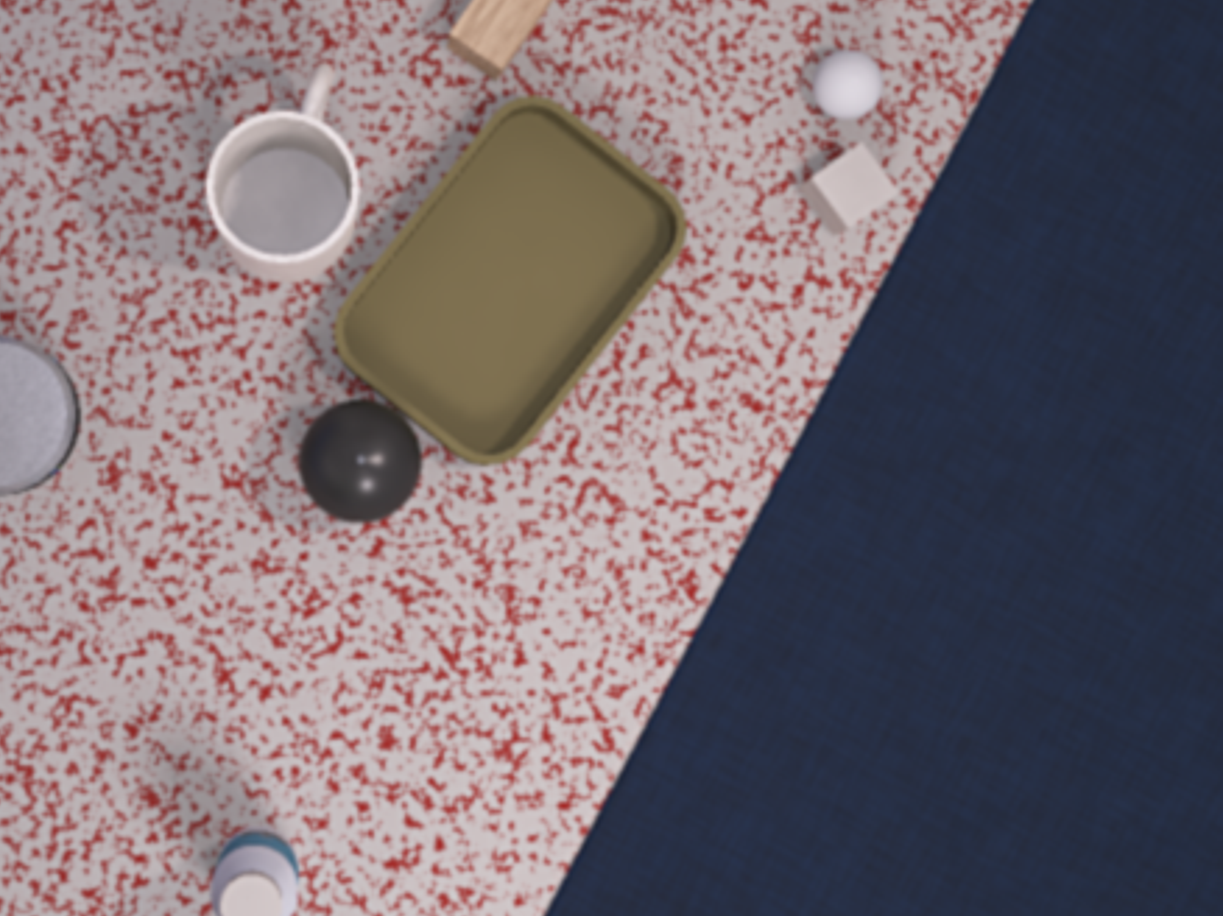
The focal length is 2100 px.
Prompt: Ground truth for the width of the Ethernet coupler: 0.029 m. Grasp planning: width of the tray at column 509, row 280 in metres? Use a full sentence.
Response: The width of the tray at column 509, row 280 is 0.126 m.

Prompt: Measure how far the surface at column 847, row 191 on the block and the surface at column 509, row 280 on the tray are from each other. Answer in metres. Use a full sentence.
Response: Measured point to point, the surface at column 847, row 191 on the block and the surface at column 509, row 280 on the tray are 0.188 m apart.

